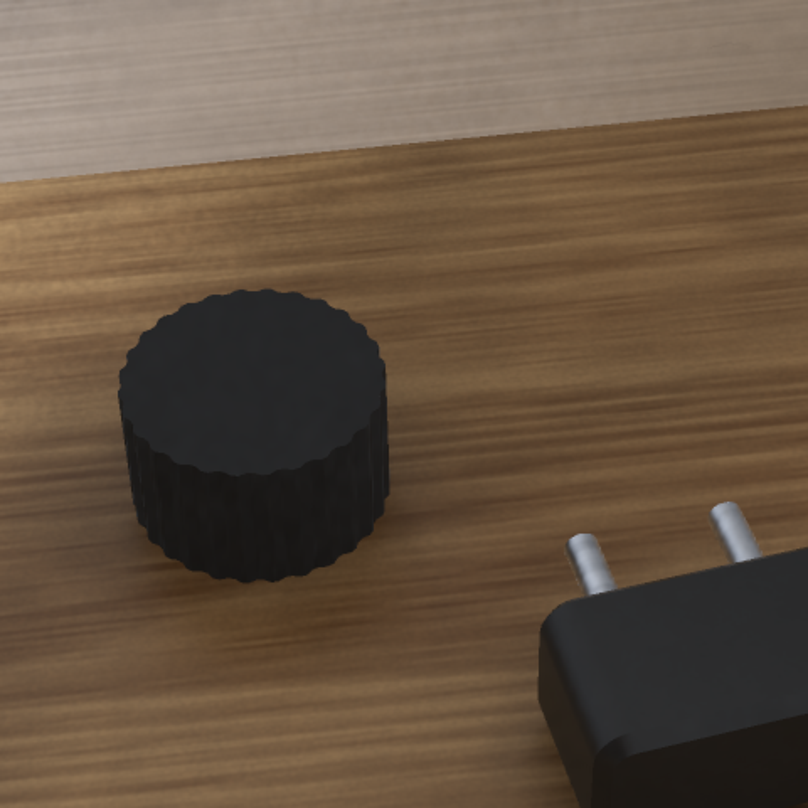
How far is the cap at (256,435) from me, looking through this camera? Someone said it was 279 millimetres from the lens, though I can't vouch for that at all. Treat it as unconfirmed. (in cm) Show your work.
Physical span ≈ 3.3 cm
Edges: (125, 440), (385, 431)
Span in pixels = √((385 - 125)² + (440 - 431)²) = 260 px
Focal length ≈ 2470 px
Distance = focal length × physical span / span in pixels = 2470 × 3.3 / 260 = 31.4 cm
